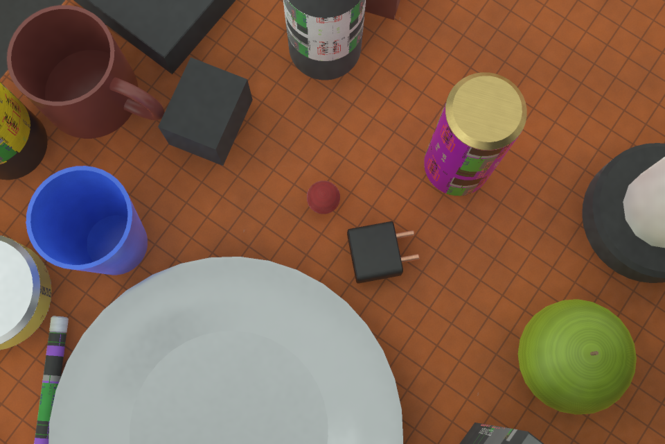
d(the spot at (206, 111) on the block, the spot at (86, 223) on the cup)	12.7 cm
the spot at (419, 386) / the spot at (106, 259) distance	25.1 cm
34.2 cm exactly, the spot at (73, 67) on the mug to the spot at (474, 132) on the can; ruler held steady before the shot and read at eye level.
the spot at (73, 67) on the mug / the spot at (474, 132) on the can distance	34.2 cm
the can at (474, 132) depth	53.8 cm
